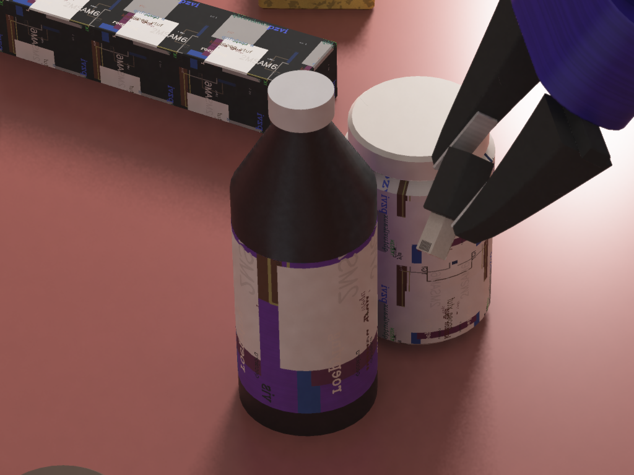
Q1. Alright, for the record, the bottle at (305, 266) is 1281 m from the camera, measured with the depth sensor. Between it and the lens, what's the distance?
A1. Roughly 1281mm. The 1281 m figure must have the wrong number or unit.

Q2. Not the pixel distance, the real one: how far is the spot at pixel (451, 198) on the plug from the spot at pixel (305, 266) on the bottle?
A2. Approximately 263mm

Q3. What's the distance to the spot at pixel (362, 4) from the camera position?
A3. Approximately 1621mm

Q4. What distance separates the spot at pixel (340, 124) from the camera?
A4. Approximately 1542mm

